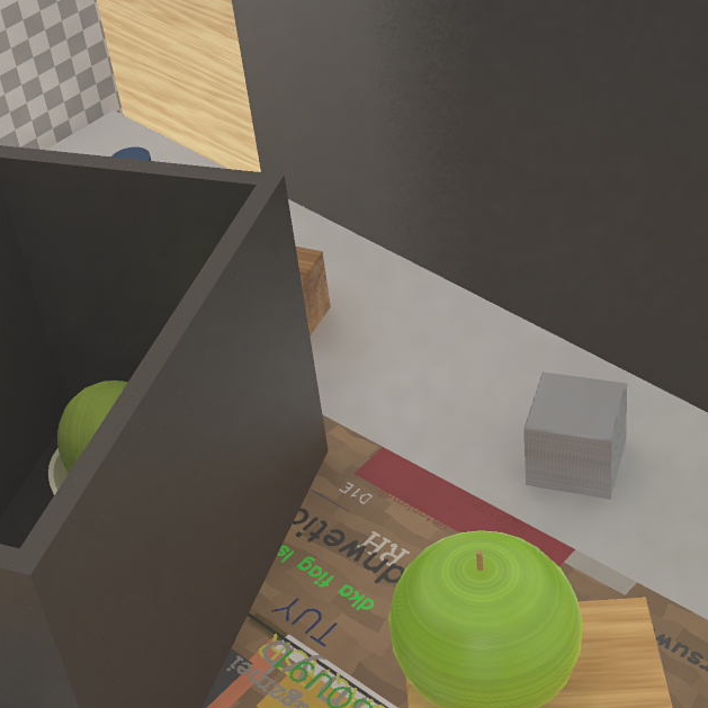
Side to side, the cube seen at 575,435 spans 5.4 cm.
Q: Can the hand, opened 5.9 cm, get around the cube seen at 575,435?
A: yes
